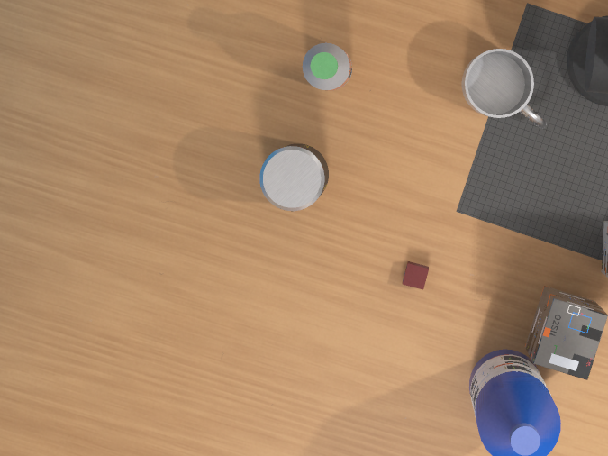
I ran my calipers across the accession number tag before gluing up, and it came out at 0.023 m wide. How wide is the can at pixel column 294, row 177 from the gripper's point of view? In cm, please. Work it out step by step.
Depth ≈ 179.8 cm
Endpoints: (269, 201), (318, 152)
Size in pixels = √((318 − 269)² + (201 − 152)²) = 69 px
Focal length ≈ 1590 px
Actual size = depth × size in pixels / focal length = 179.8 × 69 / 1590 = 7.8 cm
